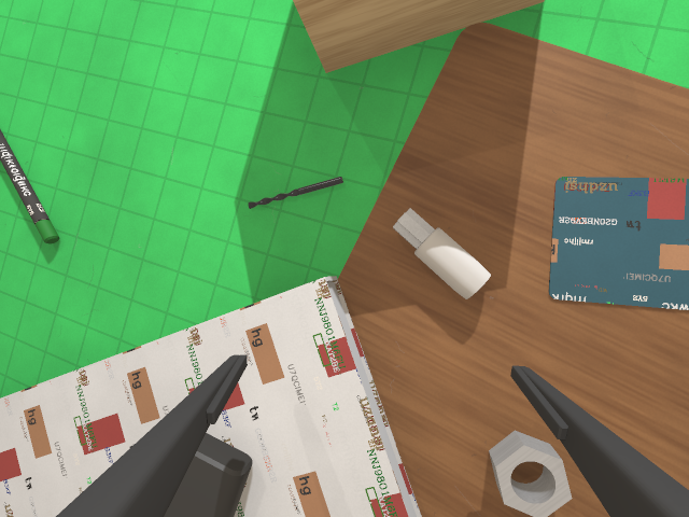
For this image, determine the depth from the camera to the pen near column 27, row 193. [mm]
206 millimeters
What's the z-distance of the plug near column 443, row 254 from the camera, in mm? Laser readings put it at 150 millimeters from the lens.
150 millimeters
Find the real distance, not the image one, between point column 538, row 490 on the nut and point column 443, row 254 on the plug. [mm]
106 millimeters
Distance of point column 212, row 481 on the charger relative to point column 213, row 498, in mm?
6 millimeters
